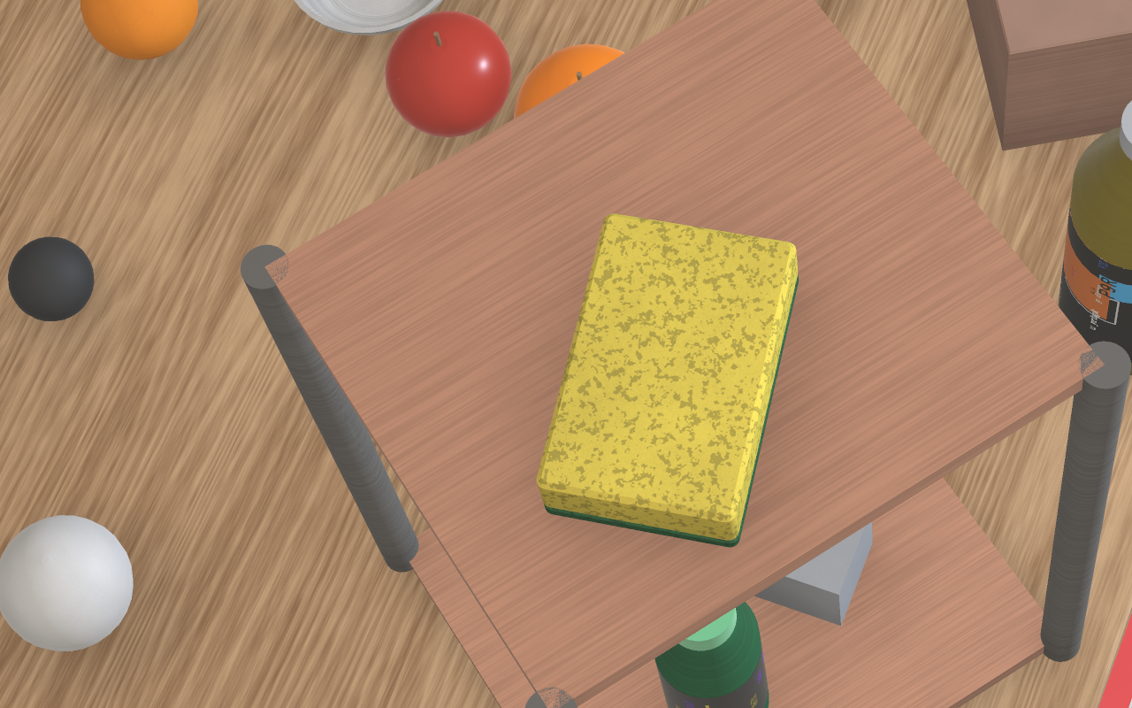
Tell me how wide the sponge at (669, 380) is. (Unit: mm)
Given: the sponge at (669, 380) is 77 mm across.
77
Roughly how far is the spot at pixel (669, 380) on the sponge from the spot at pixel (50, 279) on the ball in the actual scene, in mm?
514
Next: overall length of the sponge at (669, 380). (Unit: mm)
117
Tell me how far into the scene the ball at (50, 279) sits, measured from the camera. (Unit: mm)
1416
